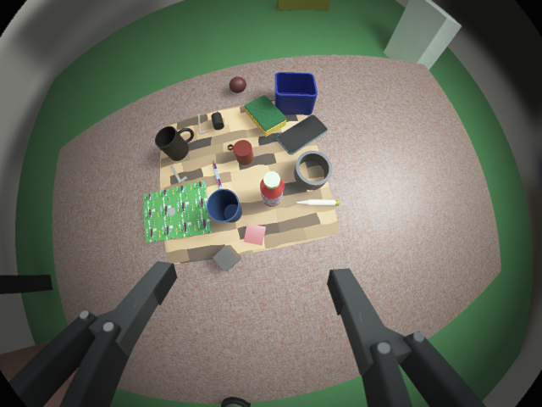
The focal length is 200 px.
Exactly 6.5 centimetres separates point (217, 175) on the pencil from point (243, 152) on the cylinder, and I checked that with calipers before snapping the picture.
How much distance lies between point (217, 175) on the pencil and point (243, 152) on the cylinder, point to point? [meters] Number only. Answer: 0.065
